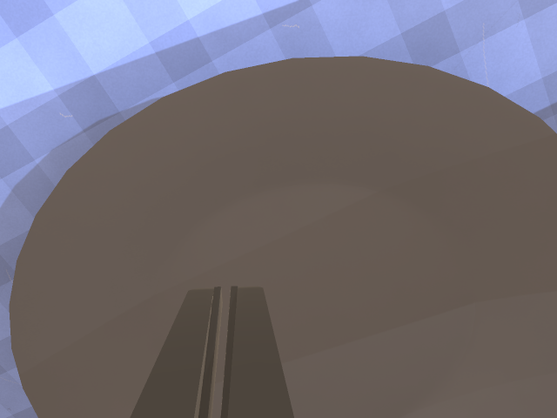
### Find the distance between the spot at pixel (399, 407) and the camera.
about 27.6cm

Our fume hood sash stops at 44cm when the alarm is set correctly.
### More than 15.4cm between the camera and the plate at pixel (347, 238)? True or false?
true

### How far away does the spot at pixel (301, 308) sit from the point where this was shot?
about 24.6cm

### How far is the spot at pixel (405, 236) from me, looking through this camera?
about 23.2cm

